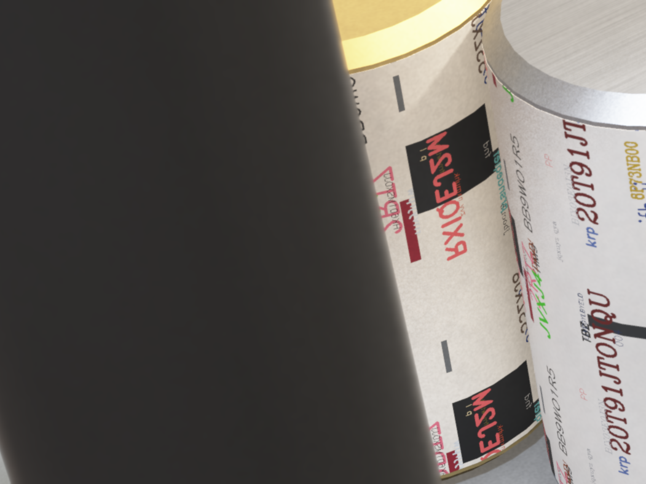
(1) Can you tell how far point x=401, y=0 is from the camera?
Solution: 587 mm
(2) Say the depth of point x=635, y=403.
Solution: 589 mm
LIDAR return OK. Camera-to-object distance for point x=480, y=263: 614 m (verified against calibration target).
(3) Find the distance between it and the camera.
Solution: That 614 m doesn't fit this picture. I'd estimate 614 mm.
